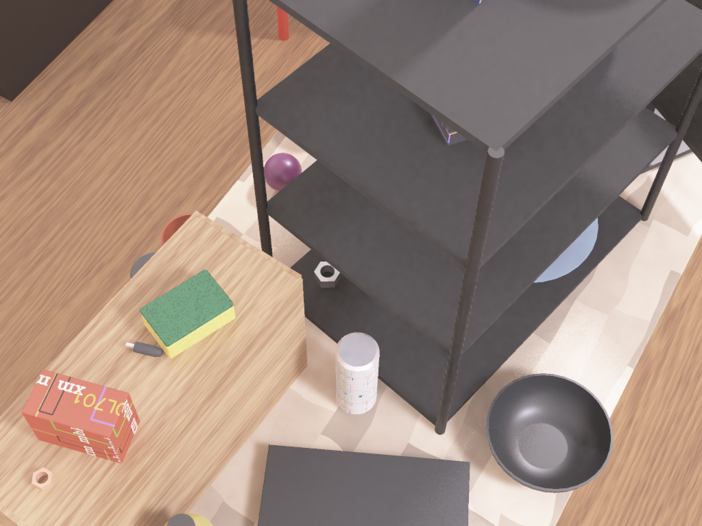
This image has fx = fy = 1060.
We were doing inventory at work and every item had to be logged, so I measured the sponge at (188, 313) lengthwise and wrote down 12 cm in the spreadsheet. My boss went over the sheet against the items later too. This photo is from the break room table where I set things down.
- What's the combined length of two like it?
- 24 cm
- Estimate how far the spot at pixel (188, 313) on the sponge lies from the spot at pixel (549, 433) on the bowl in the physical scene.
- Roughly 66.9 cm
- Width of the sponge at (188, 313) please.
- Roughly 8.6 cm
